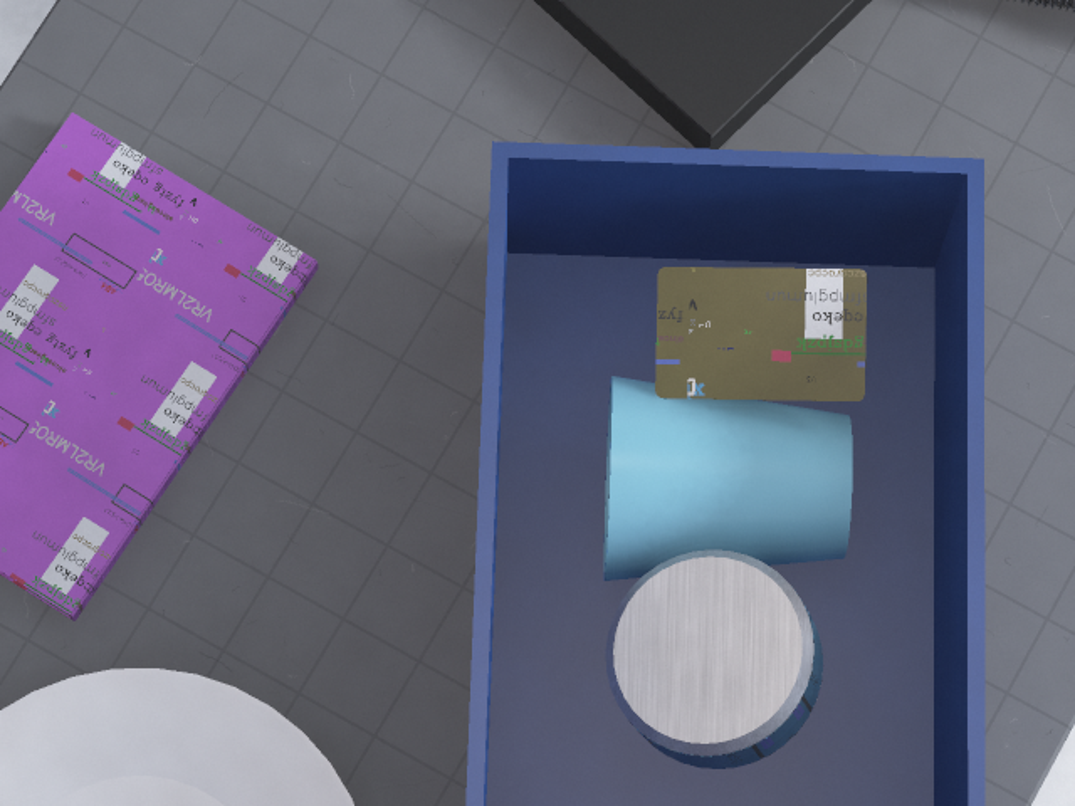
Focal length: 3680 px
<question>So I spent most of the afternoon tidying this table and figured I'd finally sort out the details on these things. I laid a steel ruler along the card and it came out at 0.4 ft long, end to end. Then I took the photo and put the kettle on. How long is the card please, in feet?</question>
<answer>0.4 ft</answer>
